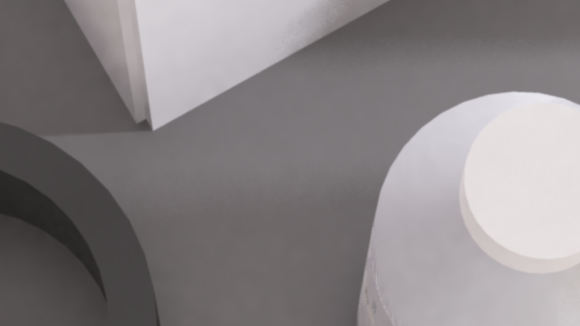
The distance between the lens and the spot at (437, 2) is 683 mm.
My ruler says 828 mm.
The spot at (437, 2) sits 828 mm from the camera.
